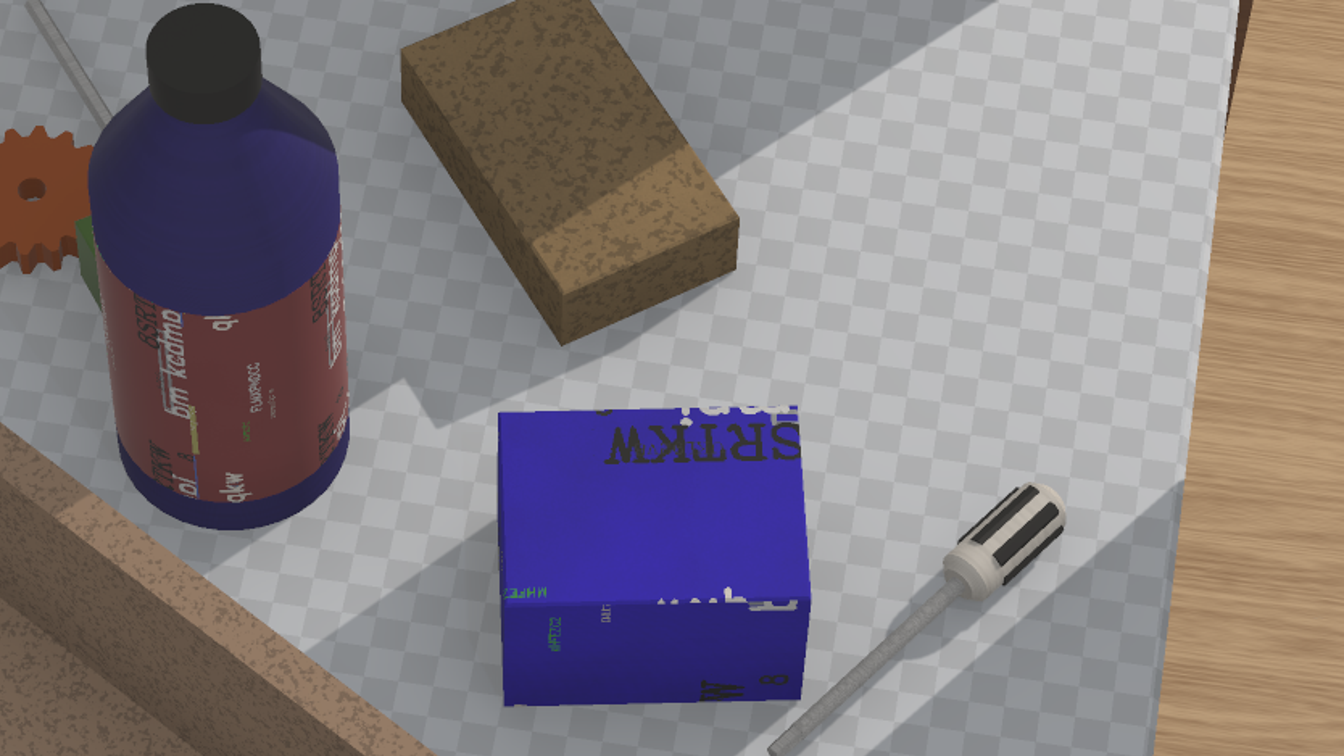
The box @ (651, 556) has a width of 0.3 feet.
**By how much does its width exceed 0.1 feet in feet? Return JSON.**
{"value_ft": 0.2}

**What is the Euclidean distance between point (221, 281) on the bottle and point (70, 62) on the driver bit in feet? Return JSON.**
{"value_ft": 0.8}

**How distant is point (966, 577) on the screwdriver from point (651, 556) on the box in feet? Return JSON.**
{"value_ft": 0.4}

